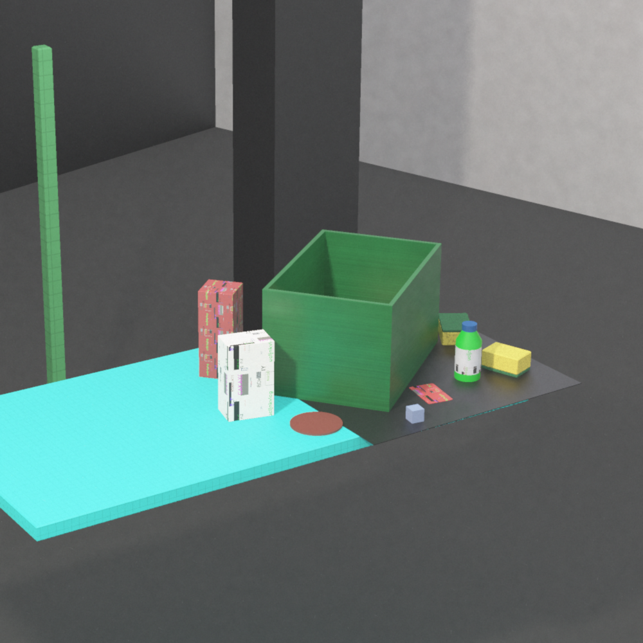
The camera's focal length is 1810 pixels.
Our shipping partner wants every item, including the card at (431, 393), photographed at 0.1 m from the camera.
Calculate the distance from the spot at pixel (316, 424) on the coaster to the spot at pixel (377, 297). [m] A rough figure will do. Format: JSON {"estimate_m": 0.5}
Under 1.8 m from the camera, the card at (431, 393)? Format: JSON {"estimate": false}
